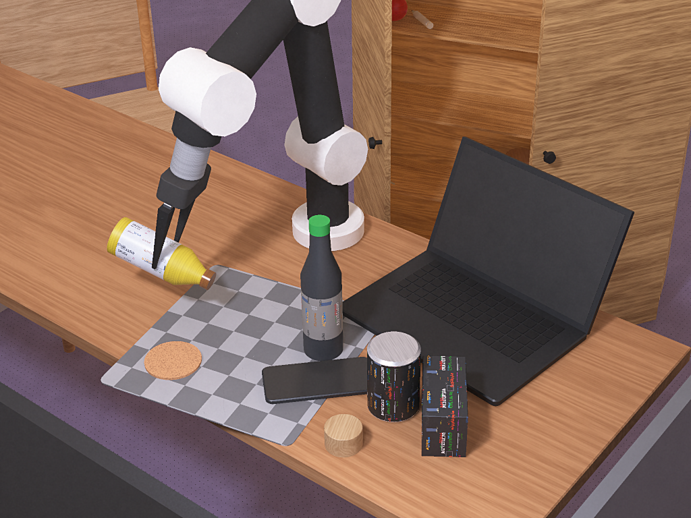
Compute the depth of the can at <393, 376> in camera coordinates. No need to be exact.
Roughly 1.6 m

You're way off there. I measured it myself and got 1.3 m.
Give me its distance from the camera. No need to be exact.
1.3 m

